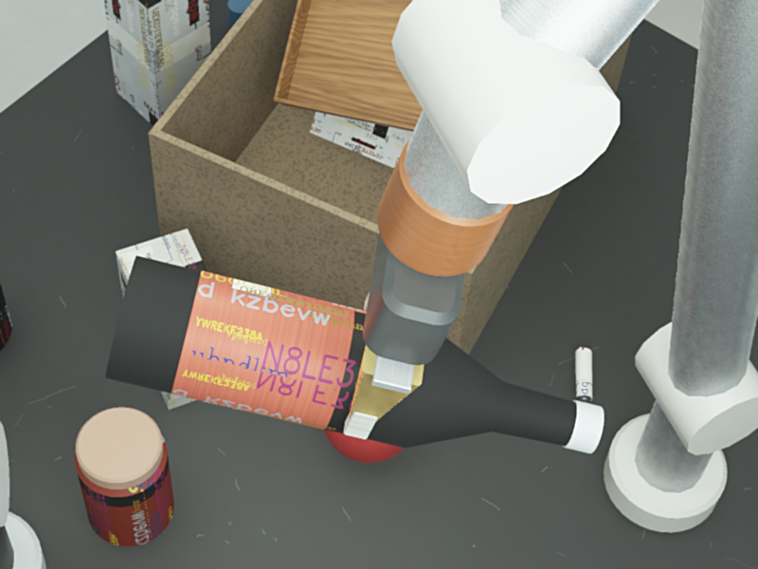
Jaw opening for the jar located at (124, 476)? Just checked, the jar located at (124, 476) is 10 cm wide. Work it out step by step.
True span = 10.0 cm (as stated)
No estimate is needed, so the answer is 10.0 cm.
